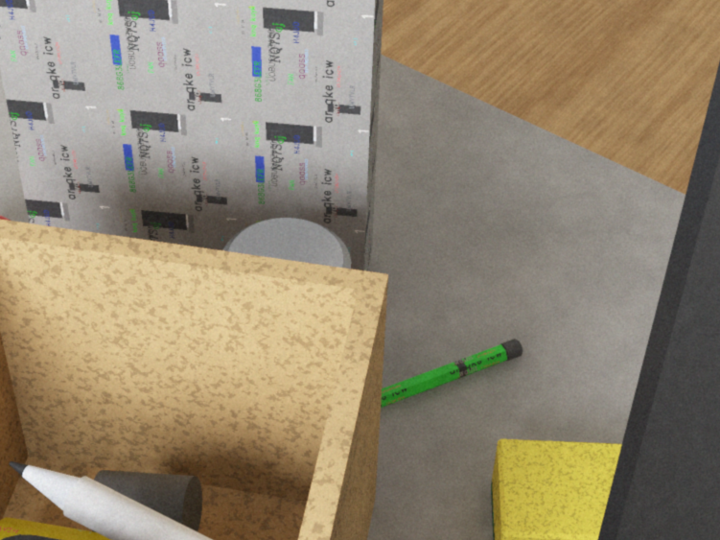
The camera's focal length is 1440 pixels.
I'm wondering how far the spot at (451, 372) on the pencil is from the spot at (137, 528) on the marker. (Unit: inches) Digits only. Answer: 10.6
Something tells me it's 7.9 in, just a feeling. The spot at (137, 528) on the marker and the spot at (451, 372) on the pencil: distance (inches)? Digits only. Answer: 10.6
